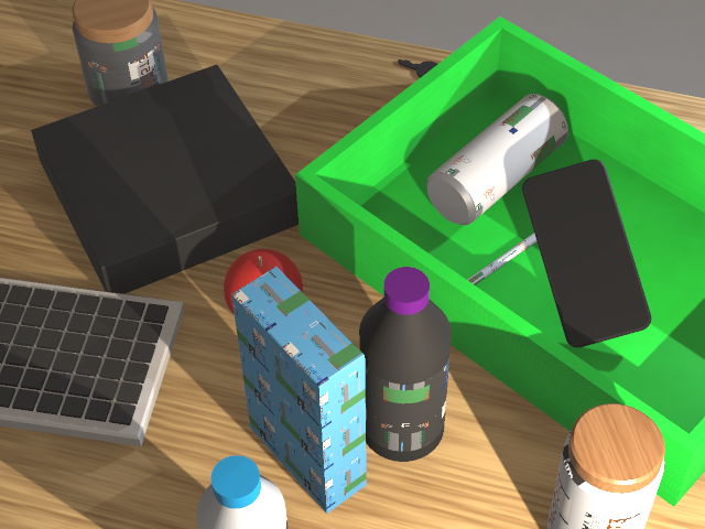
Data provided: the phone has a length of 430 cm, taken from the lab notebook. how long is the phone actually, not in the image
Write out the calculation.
430 cm can't be right, so I'll go by the picture.
Depth ≈ 103.1 cm
Edge pixels: (561, 169), (611, 338)
Apparent span = √((611 - 561)² + (338 - 169)²) = 176 px
Focal length ≈ 1310 px
Physical span = depth × apparent span / focal length = 103.1 × 176 / 1310 = 13.9 cm
